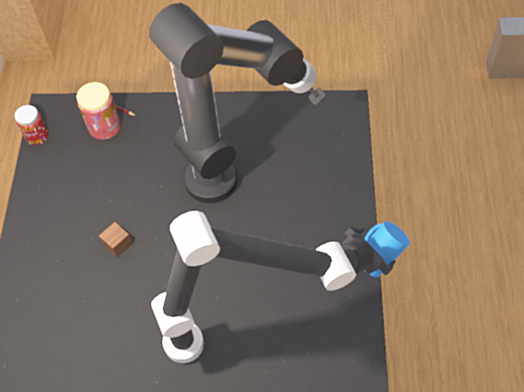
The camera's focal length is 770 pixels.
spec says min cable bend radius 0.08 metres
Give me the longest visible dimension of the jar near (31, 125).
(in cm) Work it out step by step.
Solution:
Distance ≈ 202.9 cm
Opposite edges: (22, 106), (40, 143)
Apparent size = √((40 - 22)² + (143 - 106)²) = 41 px
Actual size = distance × apparent size / focal length = 202.9 × 41 / 770 = 10.8 cm
